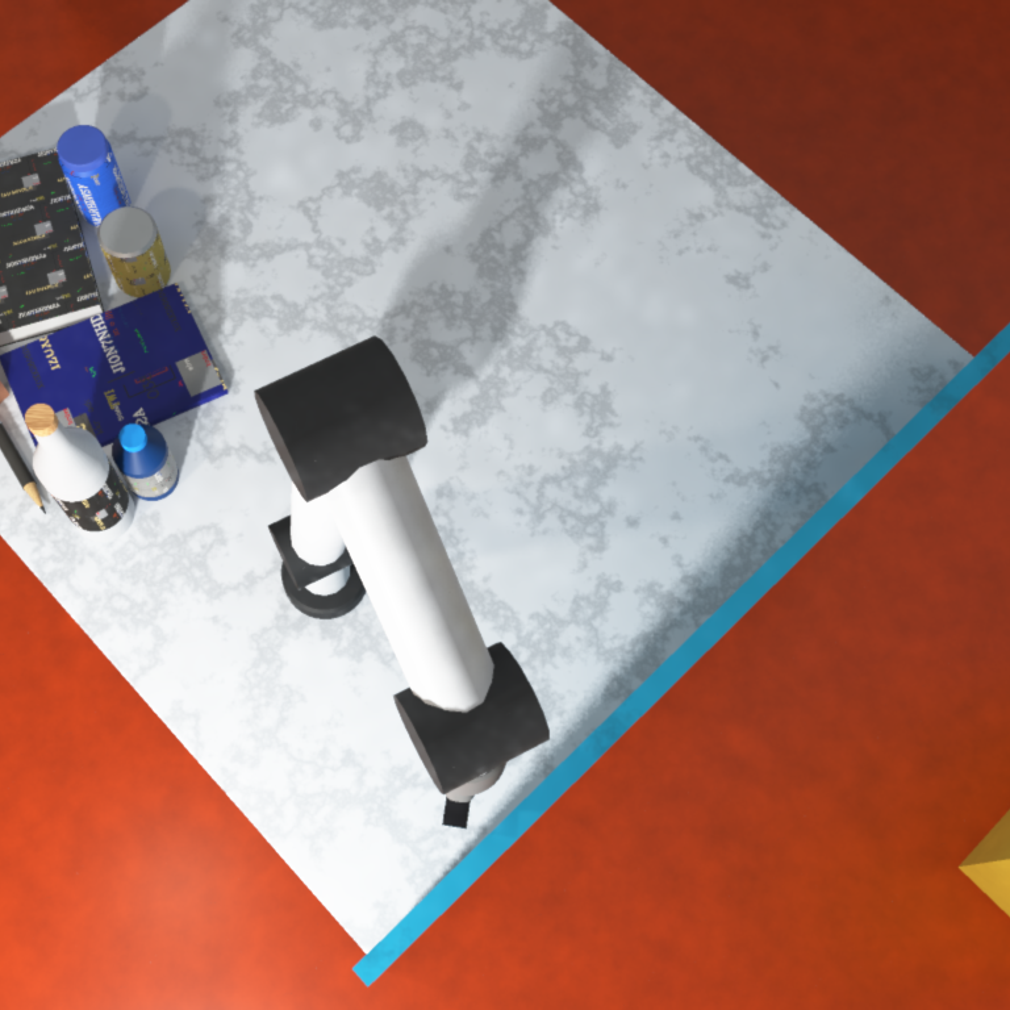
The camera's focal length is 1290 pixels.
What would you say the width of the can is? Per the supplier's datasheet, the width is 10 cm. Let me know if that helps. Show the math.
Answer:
Actual size = 10.0 cm, as given
There's nothing to calculate: the width is 10.0 cm.
